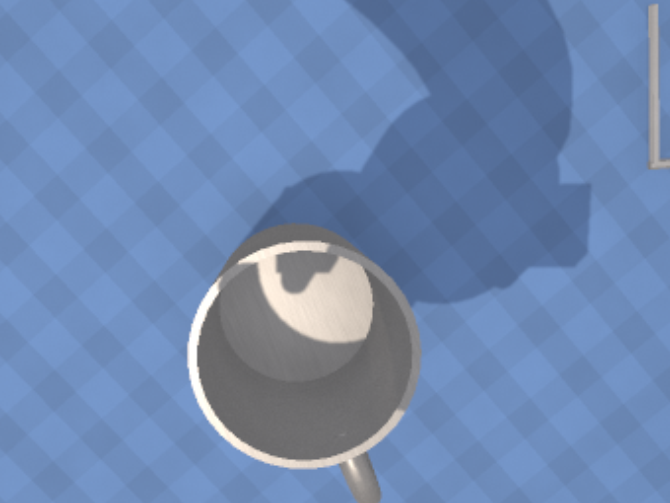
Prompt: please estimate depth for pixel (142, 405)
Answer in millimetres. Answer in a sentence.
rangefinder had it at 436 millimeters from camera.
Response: It's 436 millimeters away.

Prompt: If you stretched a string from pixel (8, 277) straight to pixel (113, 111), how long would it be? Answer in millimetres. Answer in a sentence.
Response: It comes to 118 millimeters.

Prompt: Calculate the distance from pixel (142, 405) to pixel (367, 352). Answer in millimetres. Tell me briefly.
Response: 145 millimeters

